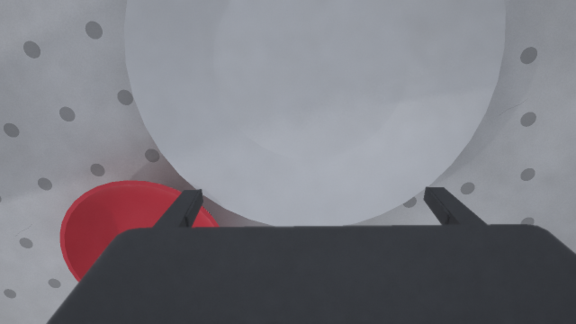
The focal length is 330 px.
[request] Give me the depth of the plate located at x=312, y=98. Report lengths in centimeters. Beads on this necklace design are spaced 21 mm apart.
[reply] 20.3
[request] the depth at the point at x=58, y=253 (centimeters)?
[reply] 25.4
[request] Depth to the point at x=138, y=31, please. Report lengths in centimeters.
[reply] 17.5
